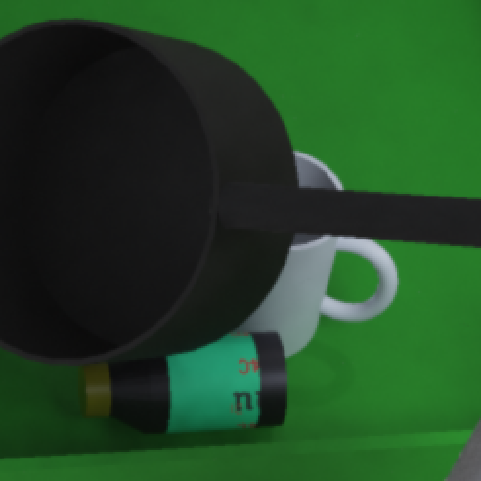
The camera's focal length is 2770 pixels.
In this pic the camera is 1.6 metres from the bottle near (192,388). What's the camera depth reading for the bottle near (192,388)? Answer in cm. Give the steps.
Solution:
Distance = 160.0 cm (given)
Answer: 160.0 cm
